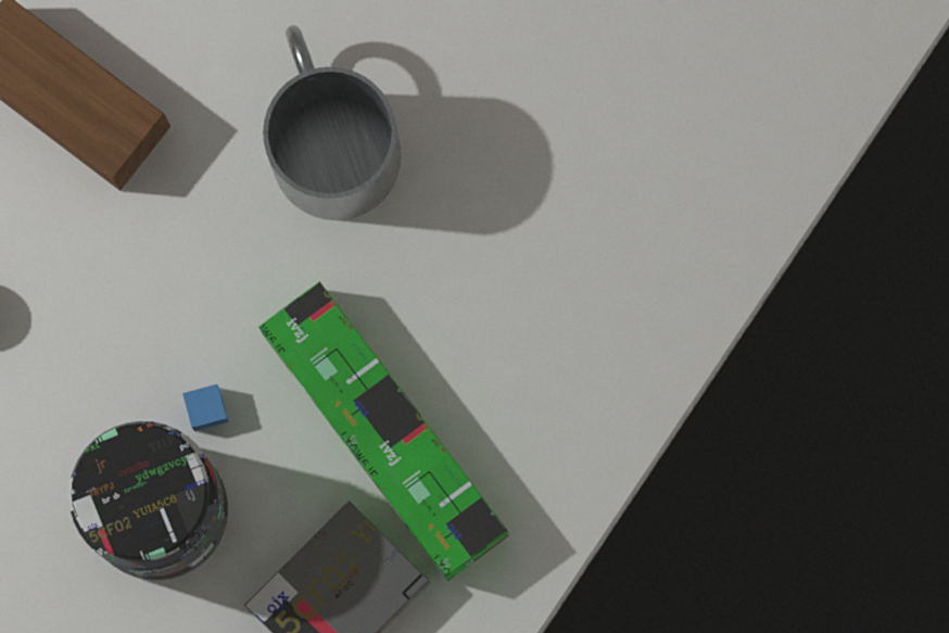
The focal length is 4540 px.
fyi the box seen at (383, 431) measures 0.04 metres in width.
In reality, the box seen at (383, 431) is 0.04 metres wide.
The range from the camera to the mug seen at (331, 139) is 2.44 metres.
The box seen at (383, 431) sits 2.39 metres from the camera.
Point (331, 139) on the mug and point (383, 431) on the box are 0.17 metres apart.
